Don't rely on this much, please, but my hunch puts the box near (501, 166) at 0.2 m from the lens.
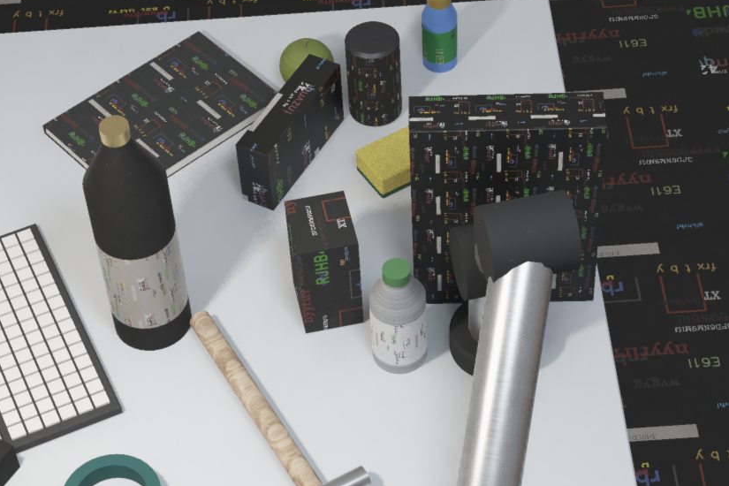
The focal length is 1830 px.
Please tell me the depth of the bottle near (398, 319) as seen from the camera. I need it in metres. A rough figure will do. 1.9 m
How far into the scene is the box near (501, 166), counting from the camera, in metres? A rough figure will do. 1.9 m
